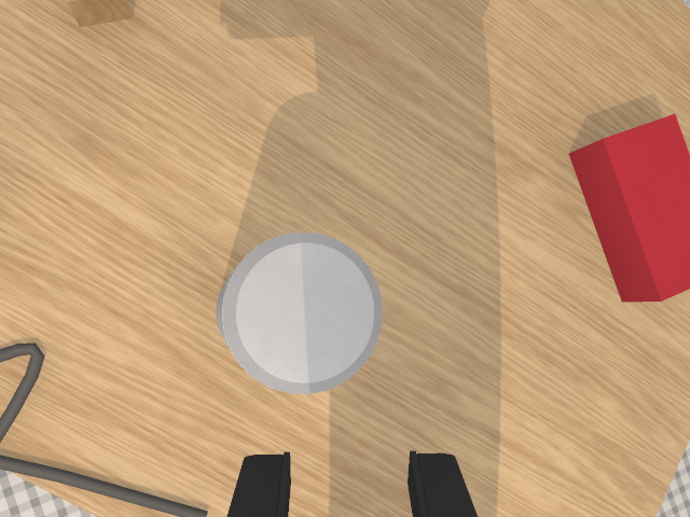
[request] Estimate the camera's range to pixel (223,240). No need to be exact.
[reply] 0.32 m.
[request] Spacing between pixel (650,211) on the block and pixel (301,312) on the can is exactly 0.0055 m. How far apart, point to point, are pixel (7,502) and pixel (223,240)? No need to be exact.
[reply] 0.16 m.
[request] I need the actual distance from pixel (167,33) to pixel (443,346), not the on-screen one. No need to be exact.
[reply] 0.23 m.
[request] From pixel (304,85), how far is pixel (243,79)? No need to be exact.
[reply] 0.03 m.
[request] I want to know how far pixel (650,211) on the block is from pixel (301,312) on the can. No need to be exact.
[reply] Roughly 0.25 m. The 0.0055 m figure must have the wrong number or unit.
